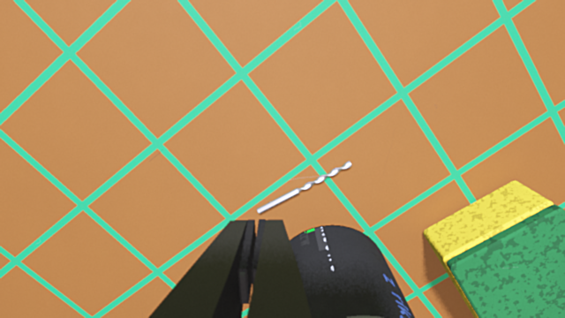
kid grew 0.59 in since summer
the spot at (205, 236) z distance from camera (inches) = 8
